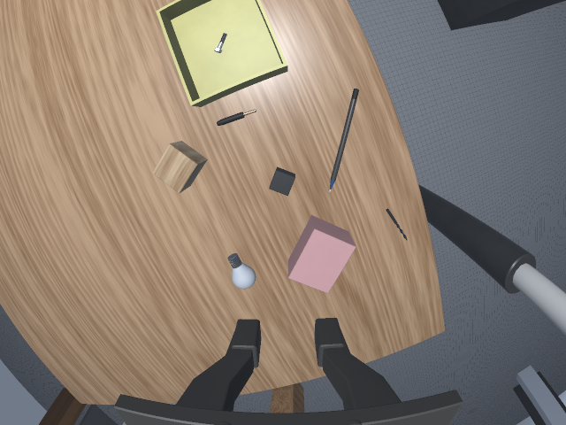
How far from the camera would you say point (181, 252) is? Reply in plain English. Point (181, 252) sits about 17.1 inches away.
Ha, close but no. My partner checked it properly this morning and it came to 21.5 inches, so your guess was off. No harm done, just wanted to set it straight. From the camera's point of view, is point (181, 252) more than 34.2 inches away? No.
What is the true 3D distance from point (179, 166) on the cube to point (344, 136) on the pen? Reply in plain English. Straight line: 10.8 inches.
